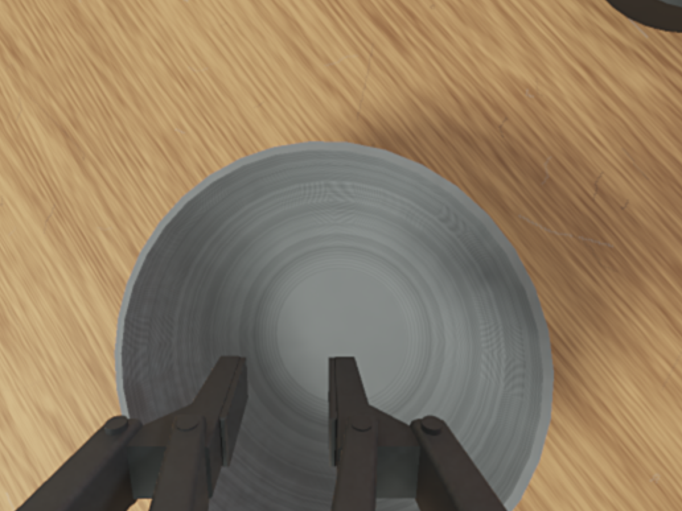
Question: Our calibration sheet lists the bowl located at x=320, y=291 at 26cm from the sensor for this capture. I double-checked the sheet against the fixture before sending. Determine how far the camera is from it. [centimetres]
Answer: 26

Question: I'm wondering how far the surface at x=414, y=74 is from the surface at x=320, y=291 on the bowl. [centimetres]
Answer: 14.2

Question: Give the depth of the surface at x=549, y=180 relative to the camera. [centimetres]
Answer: 24.2

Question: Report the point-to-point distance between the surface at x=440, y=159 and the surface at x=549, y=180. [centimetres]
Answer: 6

